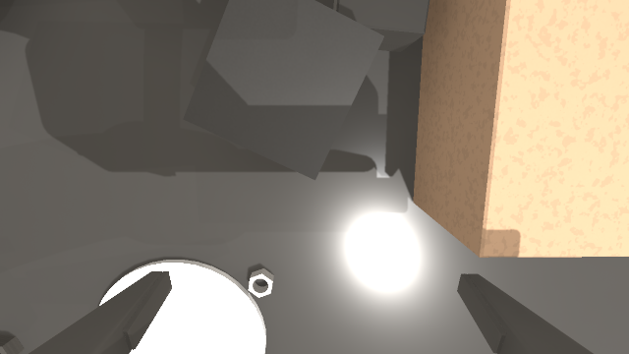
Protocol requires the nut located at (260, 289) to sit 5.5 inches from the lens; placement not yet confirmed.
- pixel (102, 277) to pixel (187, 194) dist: 2.8 inches
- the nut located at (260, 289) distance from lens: 6.9 inches
